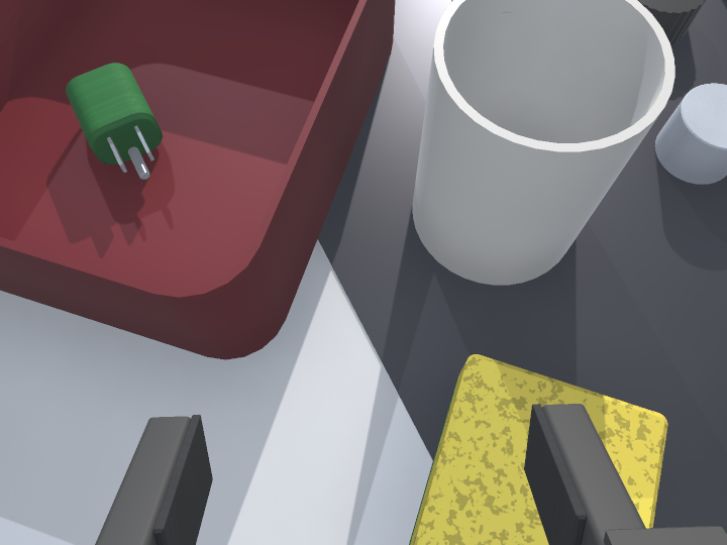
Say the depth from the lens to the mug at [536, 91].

Roughly 259 mm from the viewpoint.

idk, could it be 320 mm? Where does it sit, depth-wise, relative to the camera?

I'd say 259 mm.

